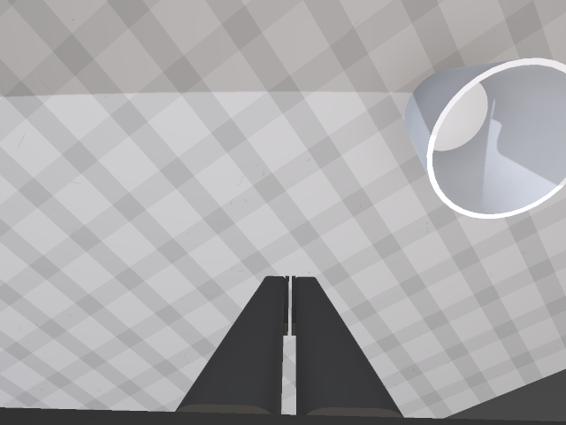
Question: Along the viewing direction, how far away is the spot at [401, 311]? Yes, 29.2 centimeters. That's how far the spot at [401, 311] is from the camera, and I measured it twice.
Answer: It's 29.2 centimeters, as stated.

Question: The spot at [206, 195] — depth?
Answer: The camera is 24.5 centimeters from the spot at [206, 195].

